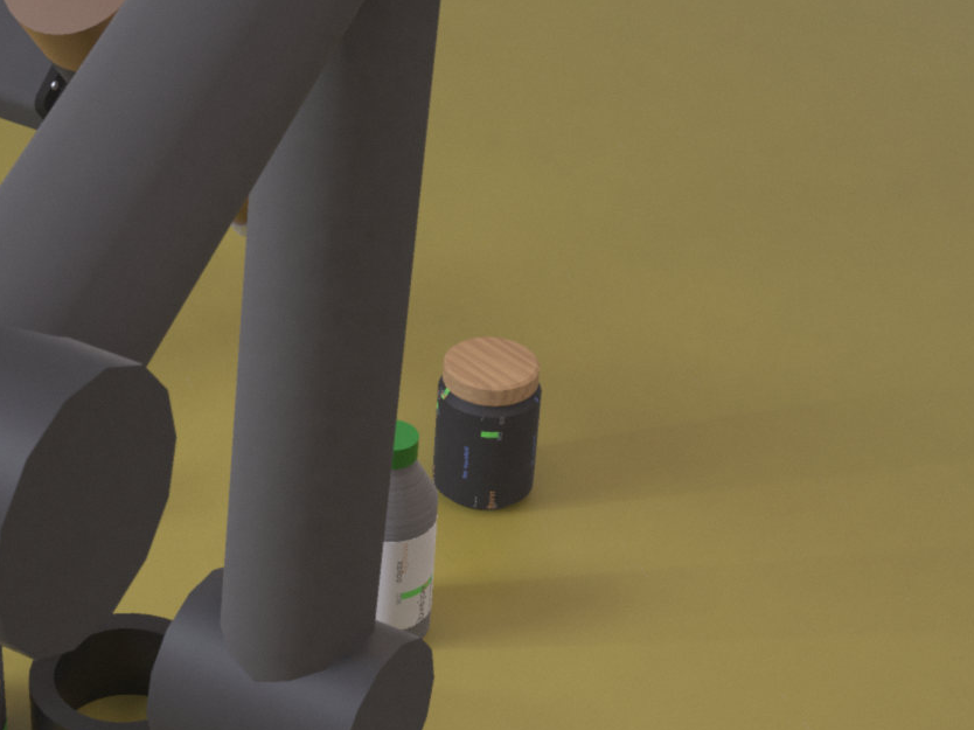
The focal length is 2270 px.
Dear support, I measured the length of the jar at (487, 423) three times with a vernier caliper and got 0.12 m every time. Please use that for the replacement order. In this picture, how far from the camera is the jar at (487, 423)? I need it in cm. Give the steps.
Physical size ≈ 12.0 cm (as stated)
Edges: (478, 510), (494, 337)
Size in the image = √((494 - 478)² + (510 - 337)²) = 174 px
Distance from the camera = focal length × physical size / size in the image = 2270 × 12.0 / 174 = 156.6 cm
